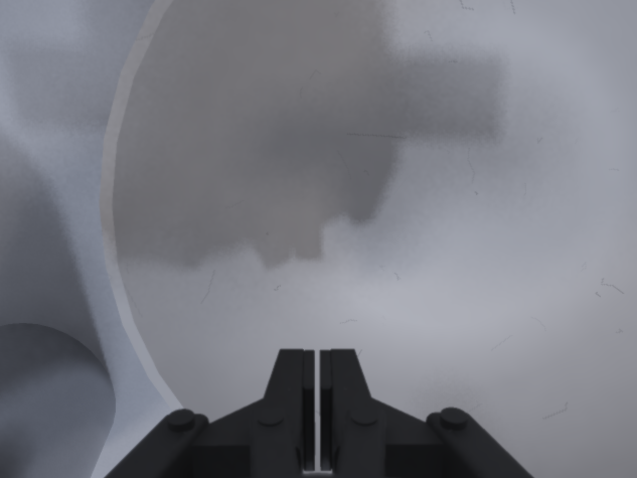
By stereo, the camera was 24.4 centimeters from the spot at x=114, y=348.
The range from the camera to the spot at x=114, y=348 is 24.4 centimeters.
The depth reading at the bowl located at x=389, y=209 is 22 centimeters.
